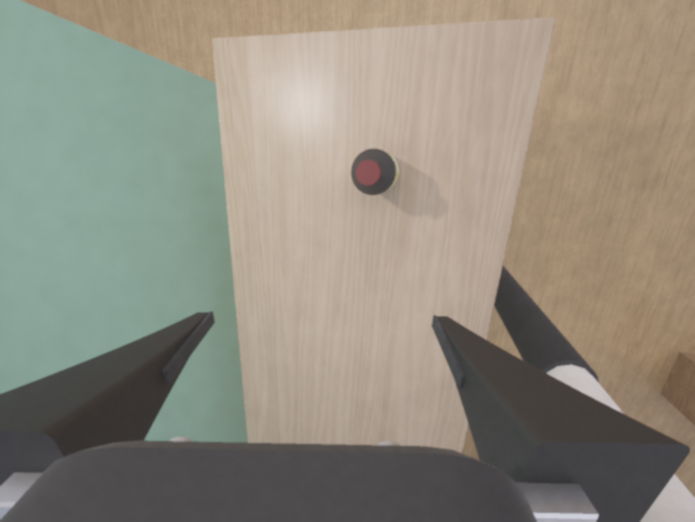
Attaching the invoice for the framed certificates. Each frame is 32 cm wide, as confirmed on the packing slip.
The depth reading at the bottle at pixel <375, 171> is 35.5 cm.
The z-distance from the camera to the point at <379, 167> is 35.9 cm.
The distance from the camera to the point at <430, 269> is 50.8 cm.
